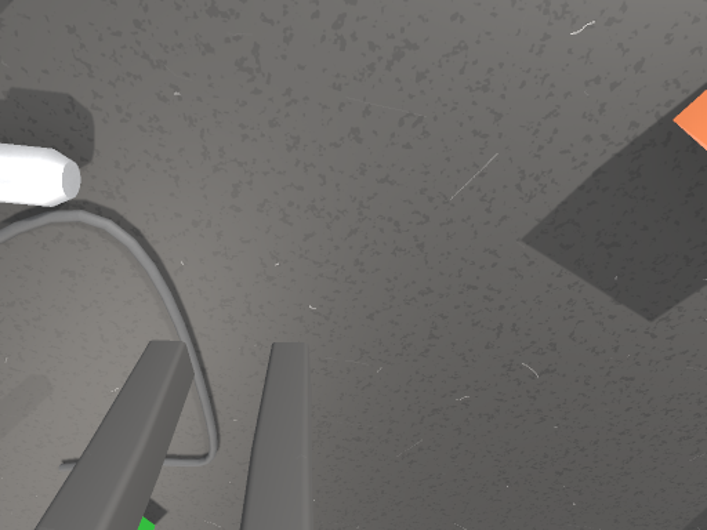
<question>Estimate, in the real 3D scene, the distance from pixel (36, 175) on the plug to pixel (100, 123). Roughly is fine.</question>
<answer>Just about 3 centimeters.</answer>
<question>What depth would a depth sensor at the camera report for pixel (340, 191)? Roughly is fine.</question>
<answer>19 centimeters from the camera.</answer>
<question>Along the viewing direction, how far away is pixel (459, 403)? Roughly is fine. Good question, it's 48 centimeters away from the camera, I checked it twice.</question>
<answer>The camera is 48 centimeters from pixel (459, 403).</answer>
